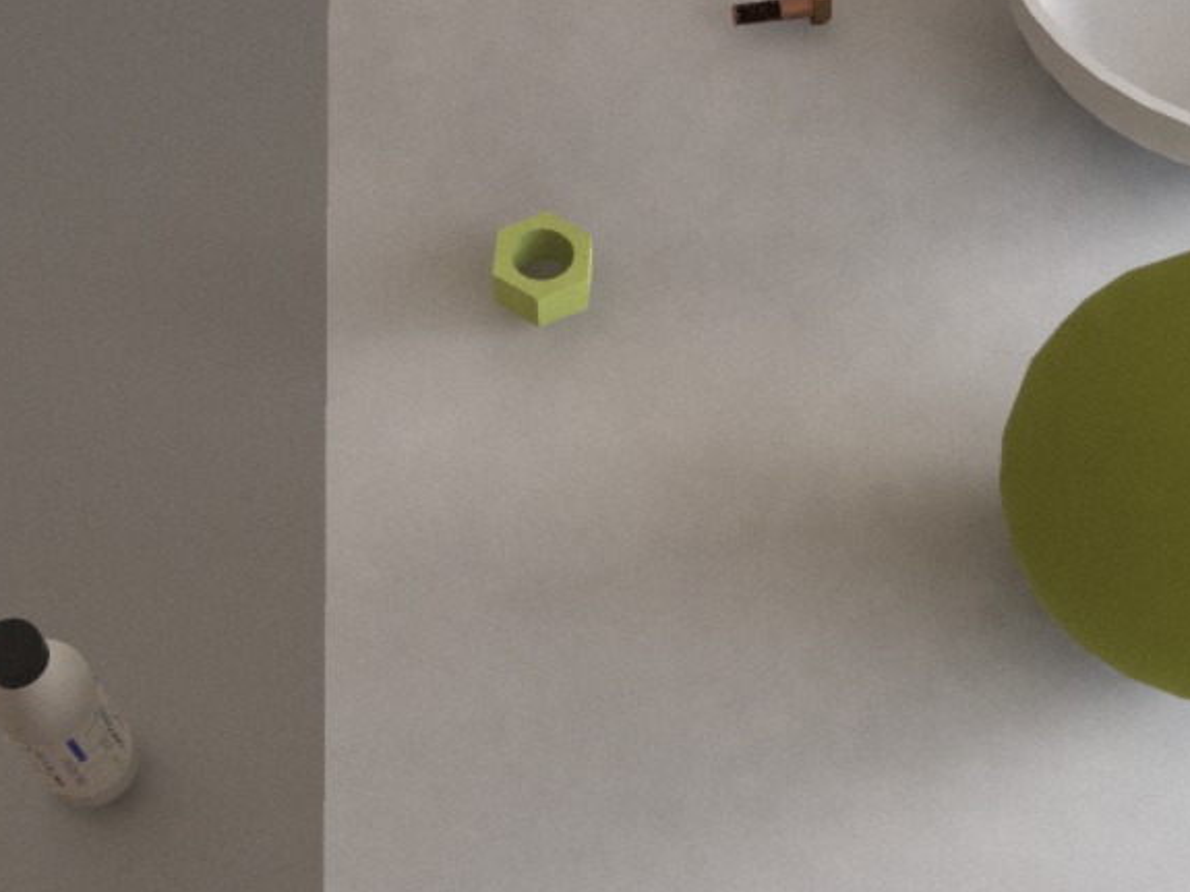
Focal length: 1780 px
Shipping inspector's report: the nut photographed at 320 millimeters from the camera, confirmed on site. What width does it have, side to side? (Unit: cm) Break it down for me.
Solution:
Distance from the camera = 32.0 cm (given)
Endpoints: (493, 269), (590, 269)
Size in the image = 590 - 493 = 97 px
Actual size = distance from the camera * size in the image / focal length = 32.0 * 97 / 1780 = 1.7 cm
